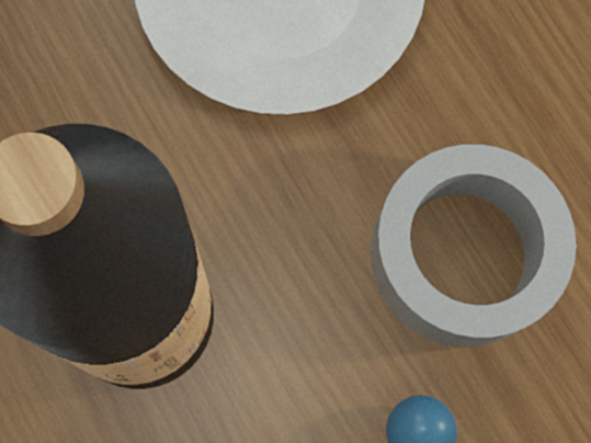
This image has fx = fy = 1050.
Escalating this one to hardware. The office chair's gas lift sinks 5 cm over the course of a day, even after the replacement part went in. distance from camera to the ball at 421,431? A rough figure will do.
58 cm
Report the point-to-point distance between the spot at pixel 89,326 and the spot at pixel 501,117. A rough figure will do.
36 cm
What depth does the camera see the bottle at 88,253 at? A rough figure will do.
36 cm
